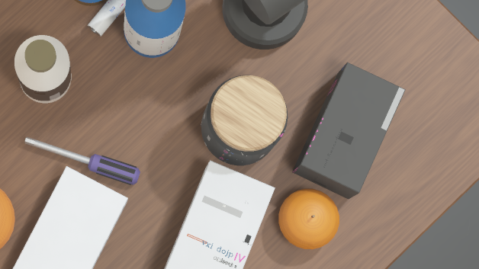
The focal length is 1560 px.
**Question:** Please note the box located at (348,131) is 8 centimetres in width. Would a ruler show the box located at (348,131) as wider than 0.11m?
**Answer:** nope

